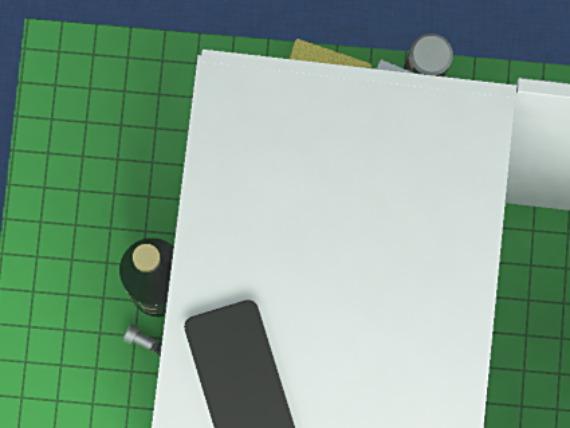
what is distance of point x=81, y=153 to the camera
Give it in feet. About 7.6 ft
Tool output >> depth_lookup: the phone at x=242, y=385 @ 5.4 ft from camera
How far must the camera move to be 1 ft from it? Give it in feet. 4.4 ft
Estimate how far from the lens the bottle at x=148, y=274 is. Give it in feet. About 6.6 ft
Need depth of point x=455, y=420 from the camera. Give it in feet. About 5.4 ft
